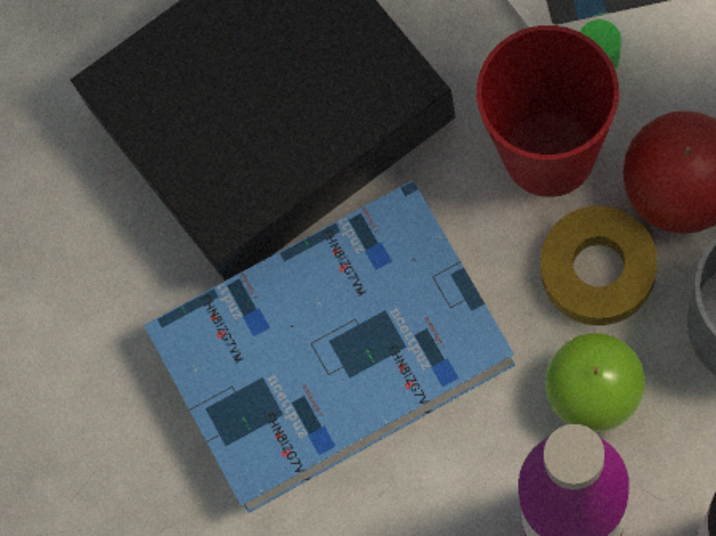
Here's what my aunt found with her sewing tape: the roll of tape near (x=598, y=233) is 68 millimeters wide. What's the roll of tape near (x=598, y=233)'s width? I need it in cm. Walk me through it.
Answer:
Real size ≈ 6.8 cm (your figure)
Answer: 6.8 cm
